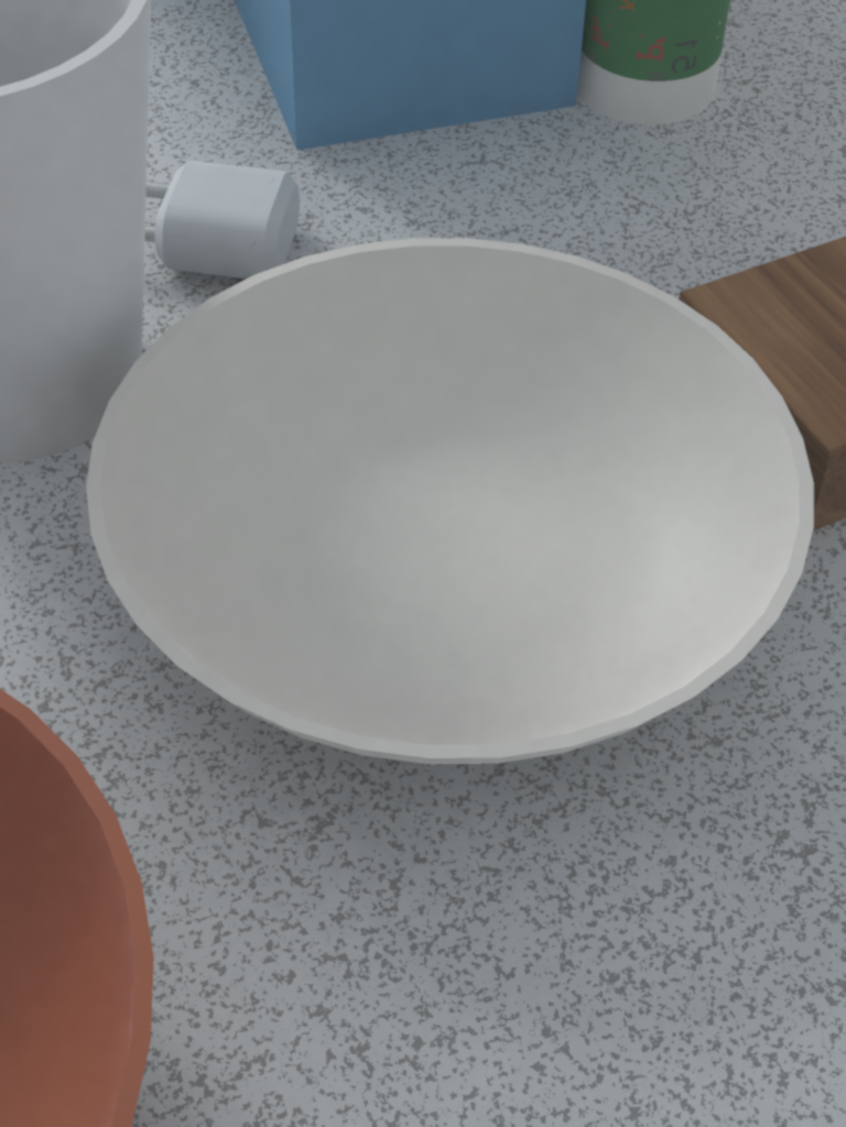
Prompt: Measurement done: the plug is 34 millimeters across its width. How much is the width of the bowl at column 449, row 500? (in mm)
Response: 138 millimeters

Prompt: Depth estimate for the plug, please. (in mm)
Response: That's 412 millimeters.

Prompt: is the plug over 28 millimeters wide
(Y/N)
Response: Y

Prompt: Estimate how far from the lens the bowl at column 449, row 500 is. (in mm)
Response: That's 372 millimeters.

